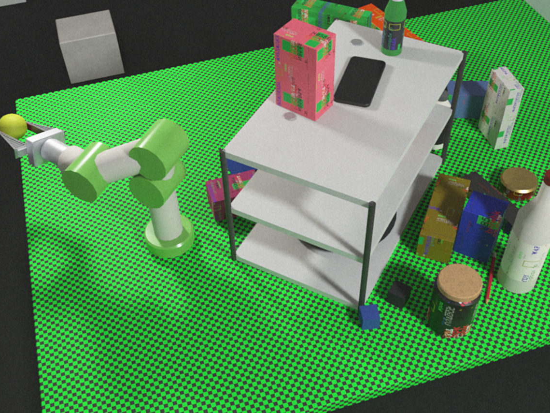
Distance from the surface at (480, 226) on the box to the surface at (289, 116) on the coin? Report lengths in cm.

Looks like 45 centimetres.

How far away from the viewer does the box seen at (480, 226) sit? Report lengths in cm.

About 141 centimetres from the camera.

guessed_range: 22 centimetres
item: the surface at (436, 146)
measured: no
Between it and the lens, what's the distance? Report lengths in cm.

It's roughly 172 centimetres from the lens.

